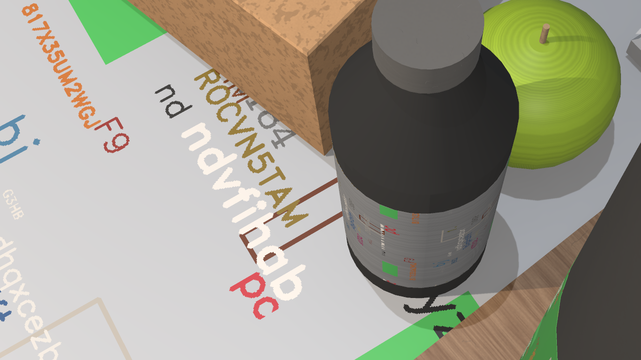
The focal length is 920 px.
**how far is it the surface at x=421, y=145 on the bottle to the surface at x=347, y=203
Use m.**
0.06 metres

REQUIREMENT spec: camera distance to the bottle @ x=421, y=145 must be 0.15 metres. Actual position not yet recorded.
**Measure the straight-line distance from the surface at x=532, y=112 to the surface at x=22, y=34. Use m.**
0.25 metres

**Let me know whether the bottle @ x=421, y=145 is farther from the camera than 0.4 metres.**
no

